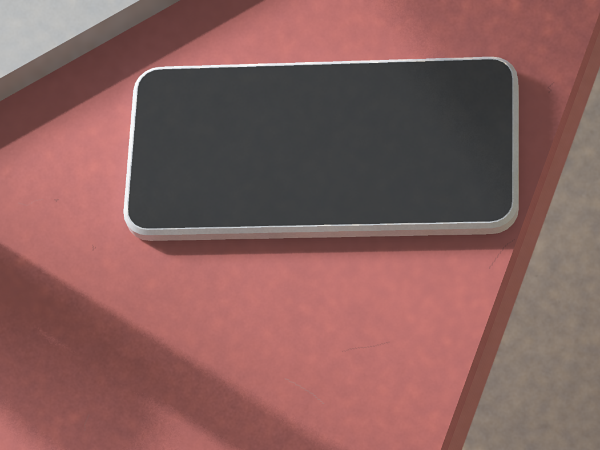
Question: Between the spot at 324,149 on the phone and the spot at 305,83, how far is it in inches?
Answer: 1.1

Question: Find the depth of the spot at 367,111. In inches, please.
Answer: 31.1

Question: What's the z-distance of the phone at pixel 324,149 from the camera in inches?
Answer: 31

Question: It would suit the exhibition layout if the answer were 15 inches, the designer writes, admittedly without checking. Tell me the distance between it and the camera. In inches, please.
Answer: 31

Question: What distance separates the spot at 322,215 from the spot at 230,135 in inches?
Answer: 1.9

